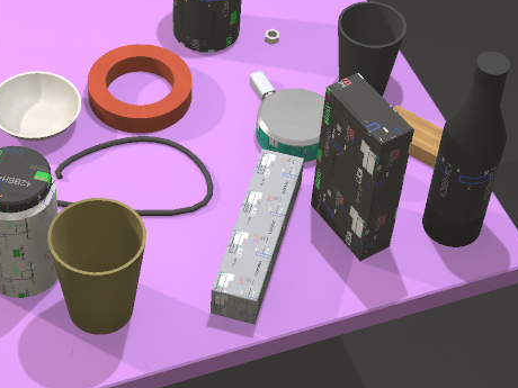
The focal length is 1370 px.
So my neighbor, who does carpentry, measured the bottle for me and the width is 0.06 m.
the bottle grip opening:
0.06 m.
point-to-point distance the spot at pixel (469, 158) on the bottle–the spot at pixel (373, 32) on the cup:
0.28 m.
